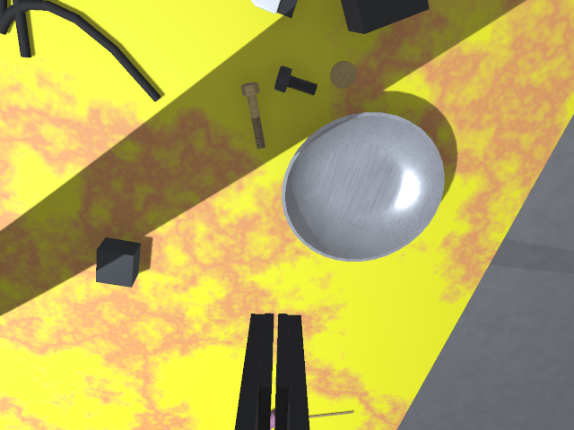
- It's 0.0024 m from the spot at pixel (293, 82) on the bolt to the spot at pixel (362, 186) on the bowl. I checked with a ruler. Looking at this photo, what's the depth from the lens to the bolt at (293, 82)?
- 0.299 m
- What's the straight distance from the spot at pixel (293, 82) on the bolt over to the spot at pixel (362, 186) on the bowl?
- I think there's been a mix-up: it looks like 0.115 m, not 0.0024 m.
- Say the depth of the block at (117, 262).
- 0.358 m
